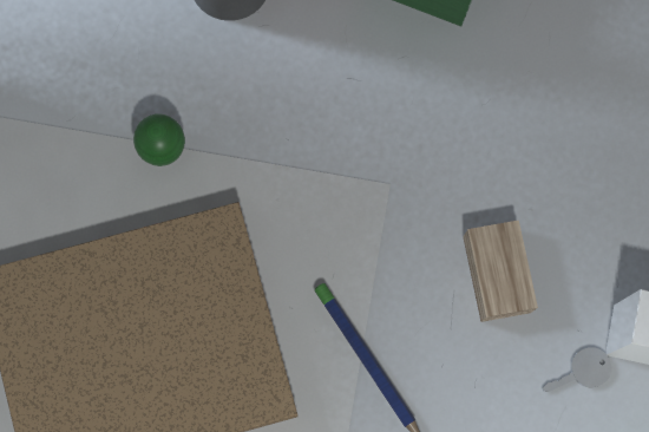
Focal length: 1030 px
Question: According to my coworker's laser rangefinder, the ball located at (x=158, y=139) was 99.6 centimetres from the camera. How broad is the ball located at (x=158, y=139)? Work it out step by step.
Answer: Depth = 99.6 cm, as given
Edge pixels: (136, 128), (182, 151)
Apparent size = √((182 − 136)² + (151 − 128)²) = 51 px
Actual size = depth × apparent size / focal length = 99.6 × 51 / 1030 = 4.9 cm
